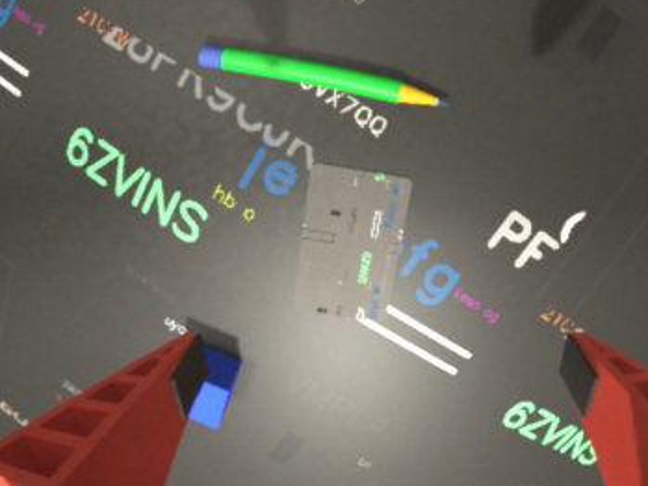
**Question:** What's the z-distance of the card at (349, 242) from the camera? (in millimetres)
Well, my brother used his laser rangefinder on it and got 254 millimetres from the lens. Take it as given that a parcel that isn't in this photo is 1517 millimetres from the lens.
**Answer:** 254 millimetres.

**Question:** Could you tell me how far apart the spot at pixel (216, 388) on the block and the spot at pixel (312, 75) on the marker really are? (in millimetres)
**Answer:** 180 millimetres.

